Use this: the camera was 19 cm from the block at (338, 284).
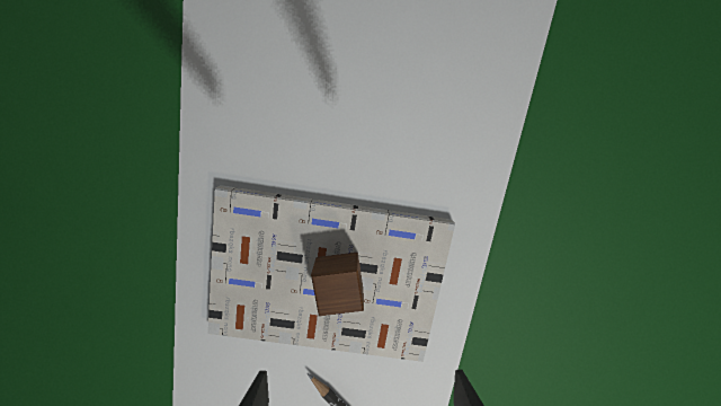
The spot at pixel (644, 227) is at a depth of 21.8 cm.
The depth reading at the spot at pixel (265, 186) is 21.1 cm.
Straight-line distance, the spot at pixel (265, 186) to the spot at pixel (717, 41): 26.2 cm.
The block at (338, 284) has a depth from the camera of 19 cm.
